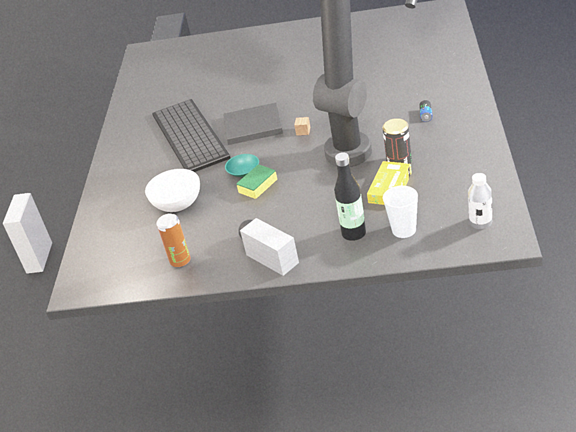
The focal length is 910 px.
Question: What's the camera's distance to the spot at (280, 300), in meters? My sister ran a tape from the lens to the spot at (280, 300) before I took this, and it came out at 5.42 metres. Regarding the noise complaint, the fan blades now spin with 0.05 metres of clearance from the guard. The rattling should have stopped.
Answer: 5.42

